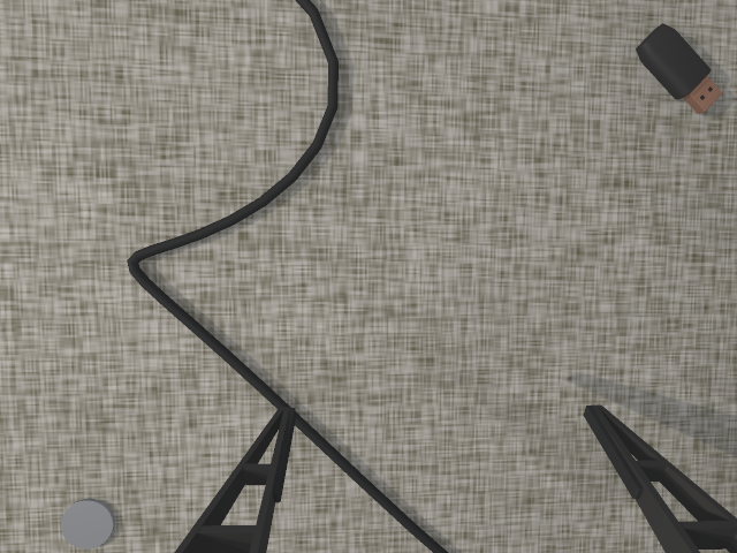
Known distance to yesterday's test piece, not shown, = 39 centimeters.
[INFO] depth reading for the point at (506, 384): 21.3 centimeters
